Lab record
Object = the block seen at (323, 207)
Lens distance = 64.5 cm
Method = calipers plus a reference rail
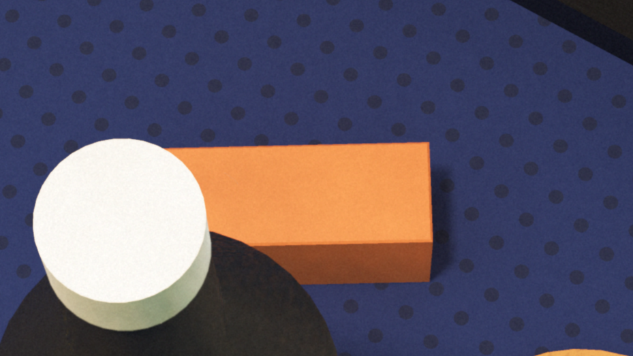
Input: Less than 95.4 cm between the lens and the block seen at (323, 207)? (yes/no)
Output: yes
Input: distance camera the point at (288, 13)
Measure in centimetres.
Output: 70
